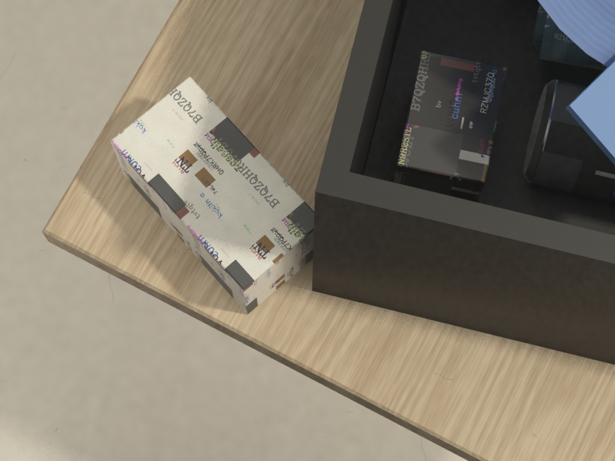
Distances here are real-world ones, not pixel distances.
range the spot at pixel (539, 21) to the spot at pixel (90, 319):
83.7 cm
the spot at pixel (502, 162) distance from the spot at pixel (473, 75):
8.2 cm
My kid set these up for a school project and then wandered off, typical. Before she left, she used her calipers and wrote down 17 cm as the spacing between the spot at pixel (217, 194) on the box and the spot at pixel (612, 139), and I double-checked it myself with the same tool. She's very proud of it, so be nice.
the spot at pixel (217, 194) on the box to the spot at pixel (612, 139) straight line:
17 cm
